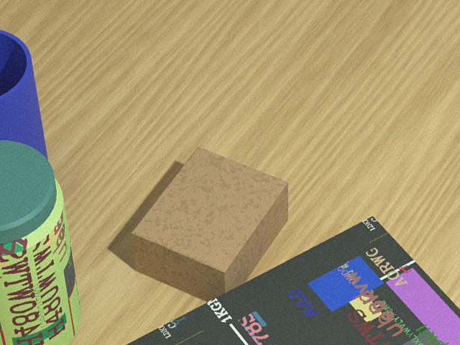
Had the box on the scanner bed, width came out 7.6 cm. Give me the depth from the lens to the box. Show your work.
Actual size ≈ 7.6 cm (from the question)
Edges: (162, 192), (260, 260)
Size in the image = √((260 - 162)² + (260 - 192)²) = 119 px
Focal length ≈ 1550 px
Depth = focal length · actual size / size in the image = 1550 · 7.6 / 119 = 99.0 cm
